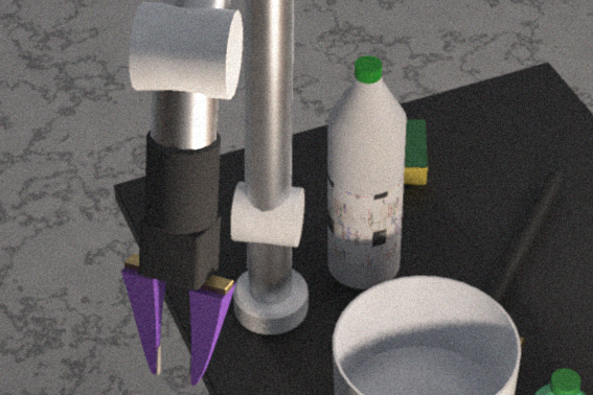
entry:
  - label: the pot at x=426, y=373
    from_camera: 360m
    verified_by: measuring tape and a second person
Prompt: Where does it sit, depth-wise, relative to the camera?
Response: About 1.8m, going by the photo. Is 360m a typo?

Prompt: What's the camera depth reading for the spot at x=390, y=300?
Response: approximately 1.77m

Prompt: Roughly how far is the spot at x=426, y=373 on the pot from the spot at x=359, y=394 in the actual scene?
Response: approximately 0.18m

